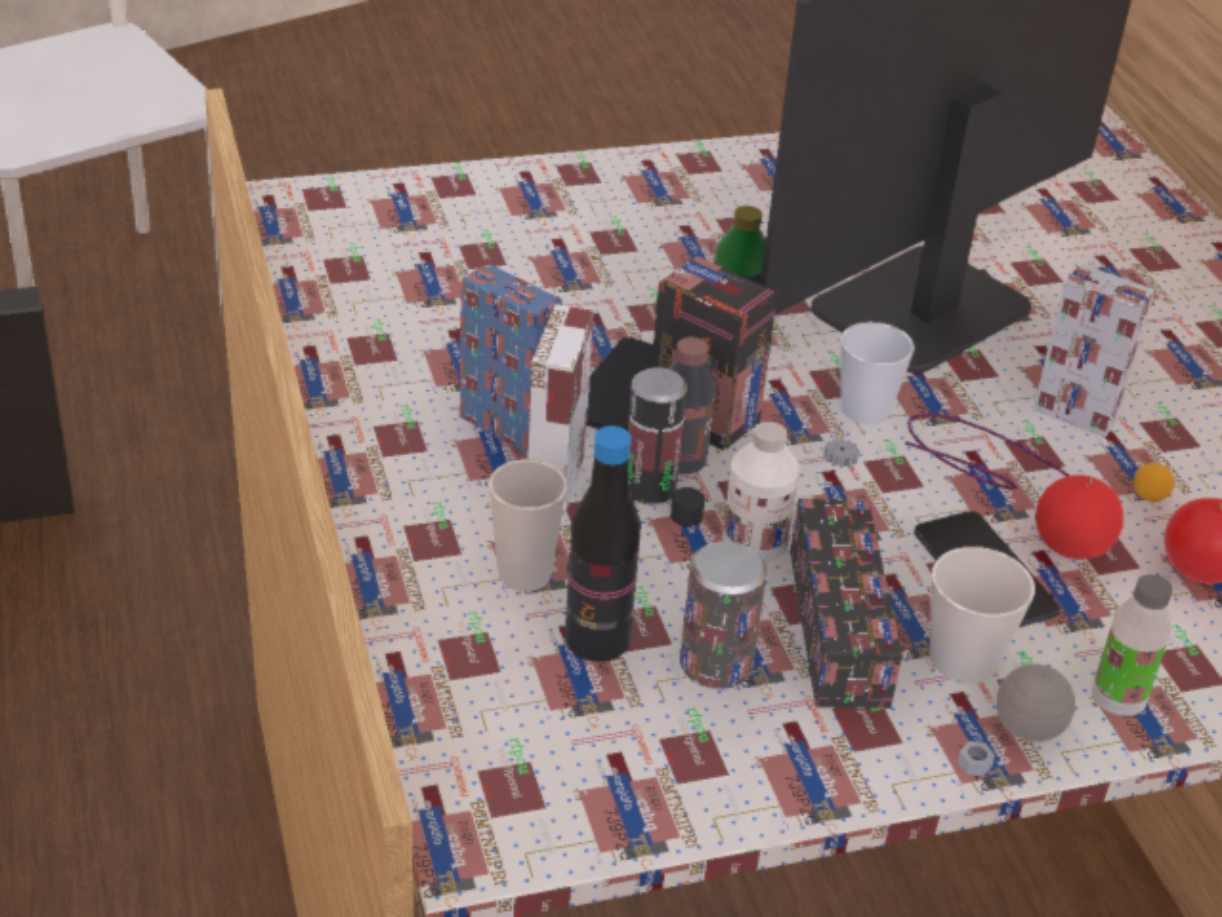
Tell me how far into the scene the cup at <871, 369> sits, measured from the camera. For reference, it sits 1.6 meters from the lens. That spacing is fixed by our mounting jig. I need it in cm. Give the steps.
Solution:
Depth ≈ 160.0 cm (your figure)
Answer: 160.0 cm
